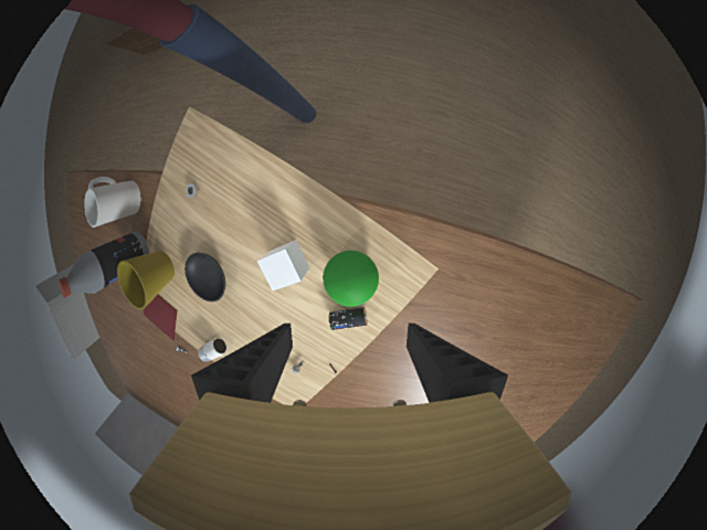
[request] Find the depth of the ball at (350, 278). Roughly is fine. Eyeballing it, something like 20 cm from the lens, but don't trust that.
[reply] The camera is 25 cm from the ball at (350, 278).
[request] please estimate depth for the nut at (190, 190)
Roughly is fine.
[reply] Around 29 cm.
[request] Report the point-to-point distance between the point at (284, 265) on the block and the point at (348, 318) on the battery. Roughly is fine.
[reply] That's roughly 11 cm.
